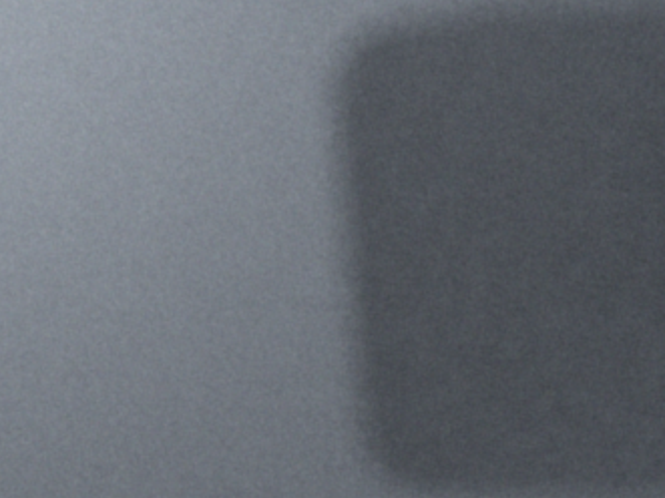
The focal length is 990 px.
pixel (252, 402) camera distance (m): 0.096
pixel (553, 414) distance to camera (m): 0.099
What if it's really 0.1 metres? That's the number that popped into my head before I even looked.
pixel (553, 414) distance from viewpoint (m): 0.099
